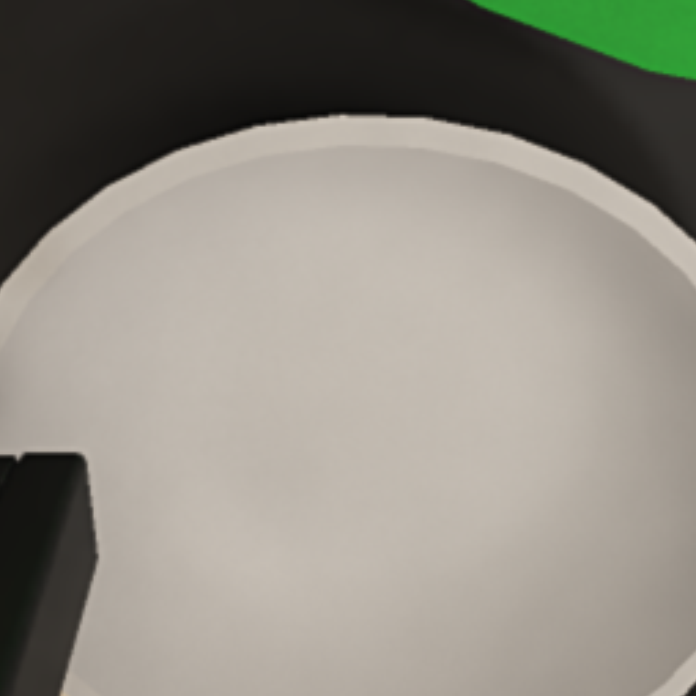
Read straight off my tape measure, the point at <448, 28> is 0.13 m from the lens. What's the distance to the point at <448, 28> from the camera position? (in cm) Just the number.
13
